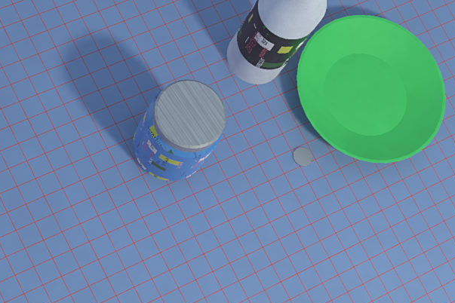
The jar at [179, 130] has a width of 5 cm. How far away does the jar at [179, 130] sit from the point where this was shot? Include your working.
Actual span ≈ 5.0 cm (as stated)
Opposite edges: (148, 109), (211, 151)
Apparent span = √((211 - 148)² + (151 - 109)²) = 76 px
Focal length ≈ 1130 px
Distance = focal length × actual span / apparent span = 1130 × 5.0 / 76 = 74.3 cm
